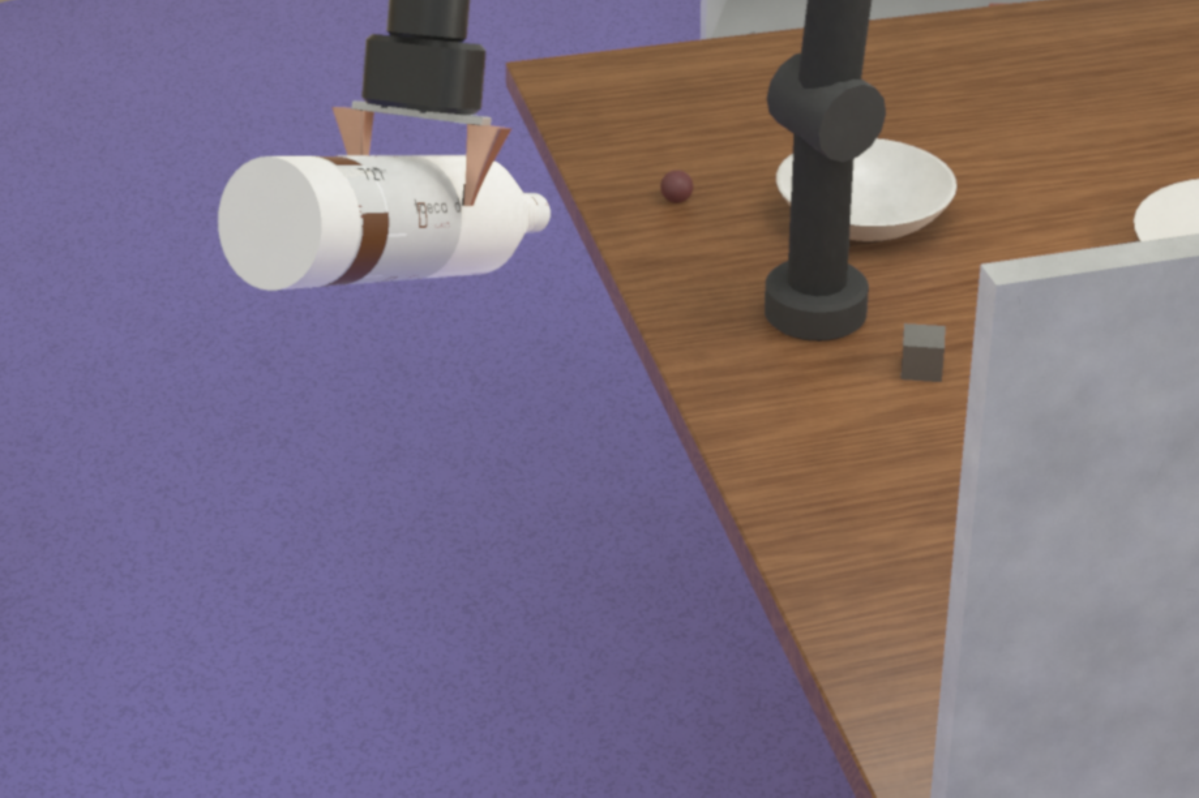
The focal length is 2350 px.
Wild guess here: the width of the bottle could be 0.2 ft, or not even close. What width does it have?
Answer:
~0.3 ft
